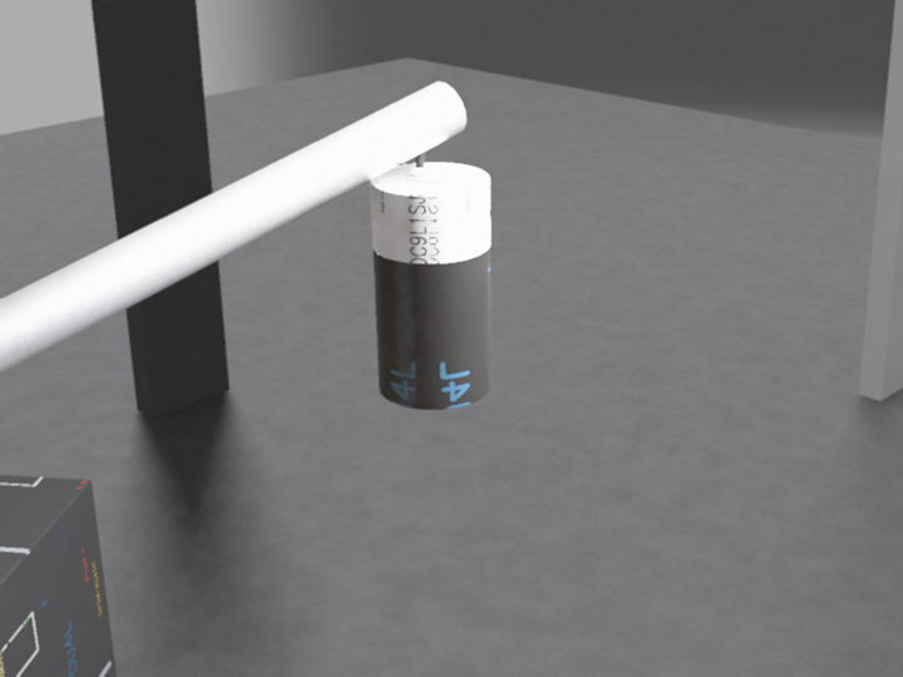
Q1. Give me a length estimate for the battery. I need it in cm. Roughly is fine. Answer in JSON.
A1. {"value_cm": 5}

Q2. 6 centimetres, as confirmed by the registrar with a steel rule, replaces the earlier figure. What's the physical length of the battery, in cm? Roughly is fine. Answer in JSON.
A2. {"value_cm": 6}

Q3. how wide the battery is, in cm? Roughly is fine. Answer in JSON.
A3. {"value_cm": 3}

